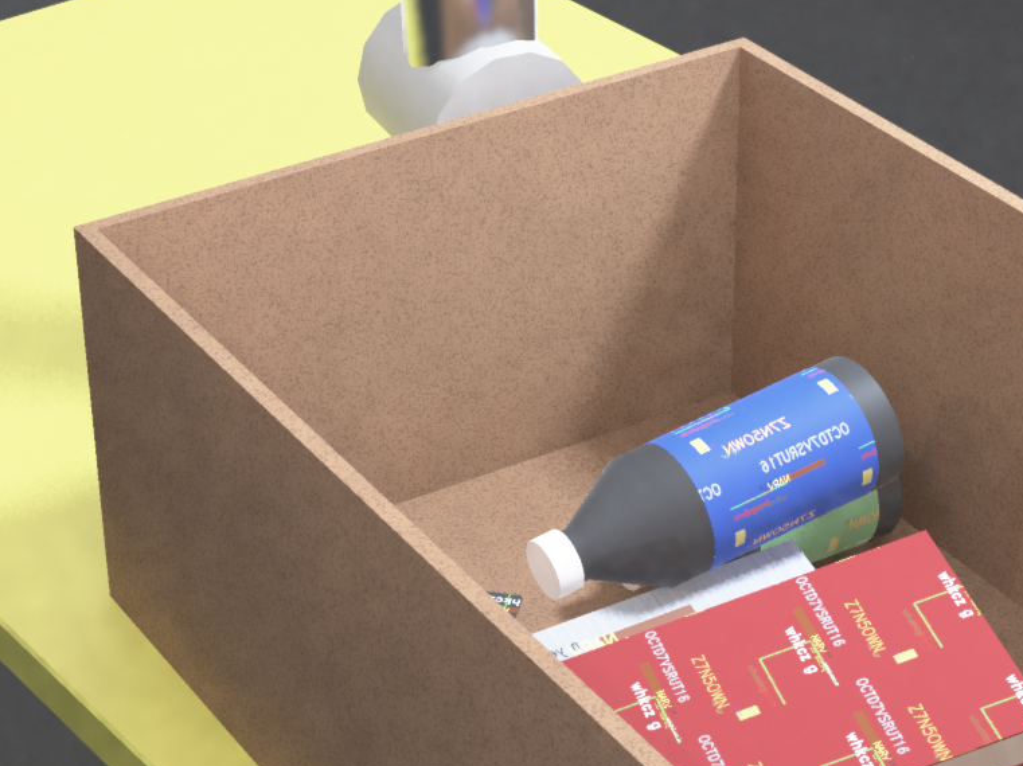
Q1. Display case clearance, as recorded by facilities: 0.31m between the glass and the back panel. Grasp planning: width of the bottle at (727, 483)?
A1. roughly 0.07m

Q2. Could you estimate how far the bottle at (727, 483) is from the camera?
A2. 1.38m.

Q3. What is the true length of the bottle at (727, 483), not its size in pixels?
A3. Somewhere around 0.19m.

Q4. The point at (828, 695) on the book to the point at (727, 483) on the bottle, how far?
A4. That's roughly 0.14m.

